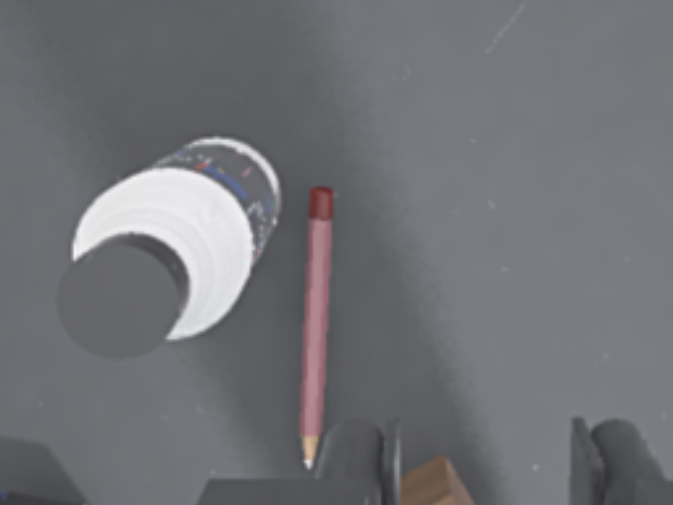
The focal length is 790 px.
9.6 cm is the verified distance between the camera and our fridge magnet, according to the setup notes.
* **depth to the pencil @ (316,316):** 33.6 cm
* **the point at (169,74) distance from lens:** 32.1 cm
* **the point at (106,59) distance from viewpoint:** 32.1 cm
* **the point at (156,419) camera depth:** 36.1 cm
